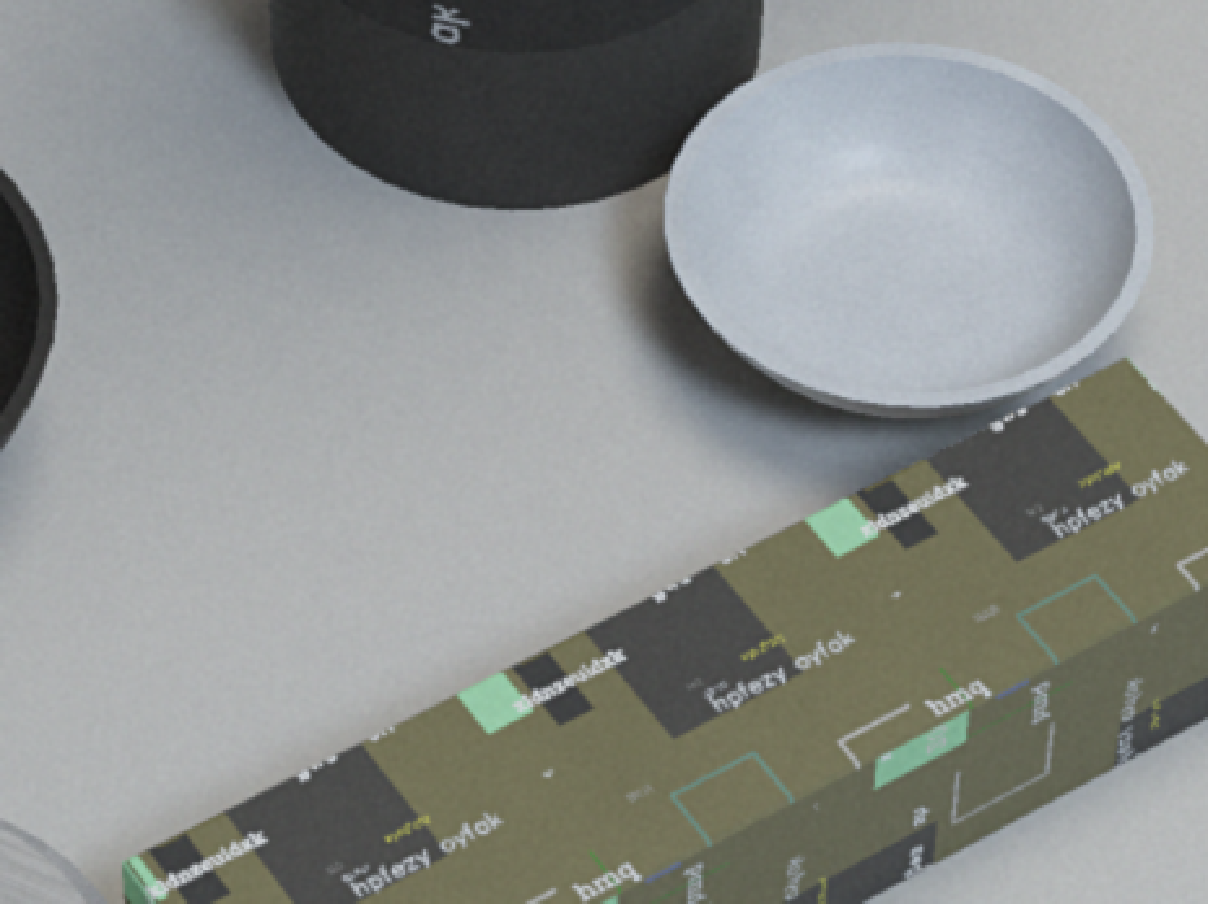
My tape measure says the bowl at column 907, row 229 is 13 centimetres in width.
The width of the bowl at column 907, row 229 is 13 centimetres.
